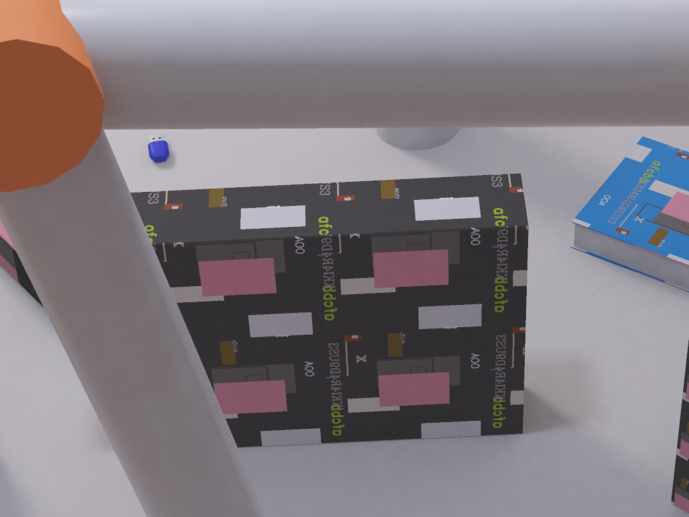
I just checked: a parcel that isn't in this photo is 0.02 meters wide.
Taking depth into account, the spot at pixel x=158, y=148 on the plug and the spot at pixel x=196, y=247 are 0.38 meters apart.
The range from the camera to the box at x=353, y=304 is 1.26 meters.
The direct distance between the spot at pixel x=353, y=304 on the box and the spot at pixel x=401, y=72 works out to 0.45 meters.
